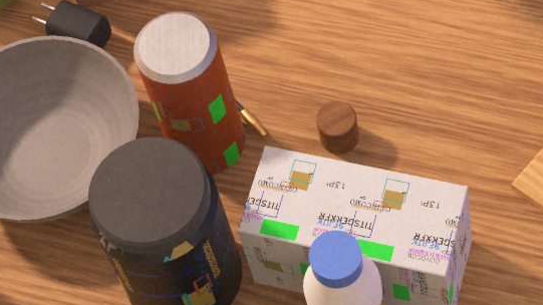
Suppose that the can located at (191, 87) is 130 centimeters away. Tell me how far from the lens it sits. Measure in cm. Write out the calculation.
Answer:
Depth = 130.0 cm (from the question)
So the depth is 130.0 cm.
